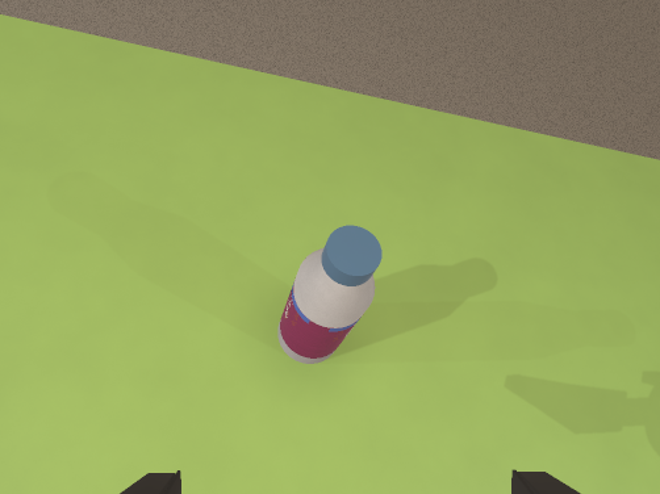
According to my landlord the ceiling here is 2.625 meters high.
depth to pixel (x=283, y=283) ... 0.386 meters
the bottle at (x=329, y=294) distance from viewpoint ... 0.268 meters
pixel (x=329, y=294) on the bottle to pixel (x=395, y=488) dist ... 0.159 meters
